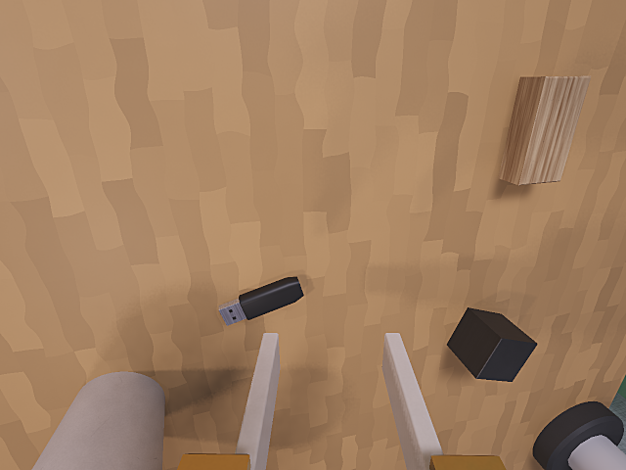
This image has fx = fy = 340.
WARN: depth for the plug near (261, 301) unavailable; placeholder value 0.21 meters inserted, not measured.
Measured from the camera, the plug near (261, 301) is 0.19 meters away.
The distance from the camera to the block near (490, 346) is 0.22 meters.
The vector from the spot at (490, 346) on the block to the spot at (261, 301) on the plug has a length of 0.15 meters.
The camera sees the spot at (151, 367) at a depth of 0.2 meters.
